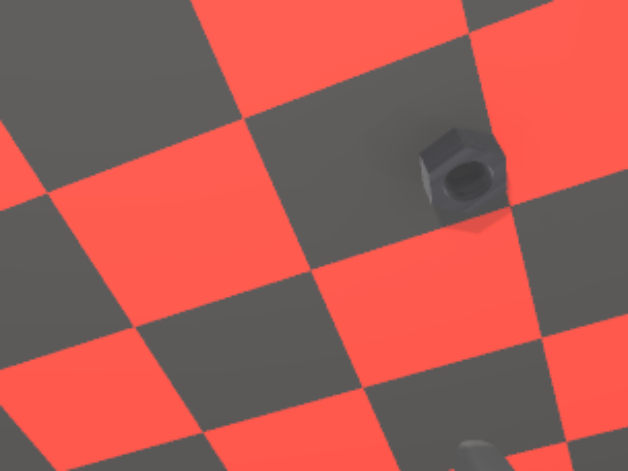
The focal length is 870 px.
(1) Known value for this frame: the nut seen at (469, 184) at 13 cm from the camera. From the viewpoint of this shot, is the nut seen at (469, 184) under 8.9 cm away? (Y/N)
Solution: N
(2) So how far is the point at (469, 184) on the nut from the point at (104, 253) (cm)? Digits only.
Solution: 5.4
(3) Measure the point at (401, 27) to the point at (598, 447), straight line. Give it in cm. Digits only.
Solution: 10.1
